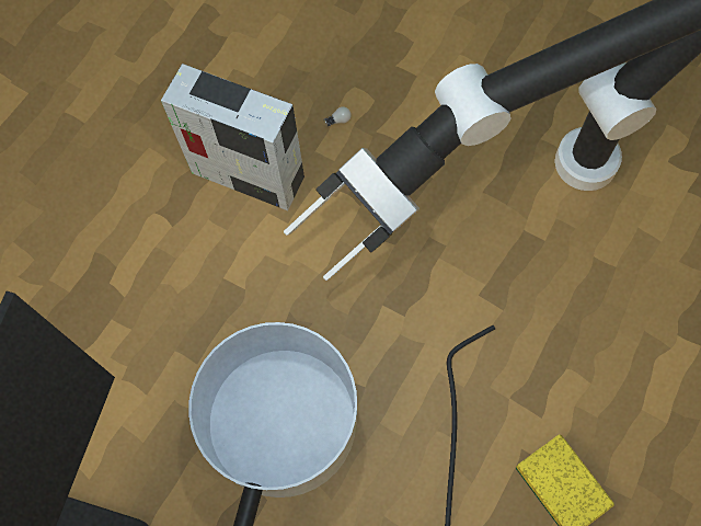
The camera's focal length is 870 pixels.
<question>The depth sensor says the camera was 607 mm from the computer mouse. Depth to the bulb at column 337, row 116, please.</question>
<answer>Approx. 1277 mm</answer>
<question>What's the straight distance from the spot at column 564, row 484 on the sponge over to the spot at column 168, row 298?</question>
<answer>Approx. 577 mm</answer>
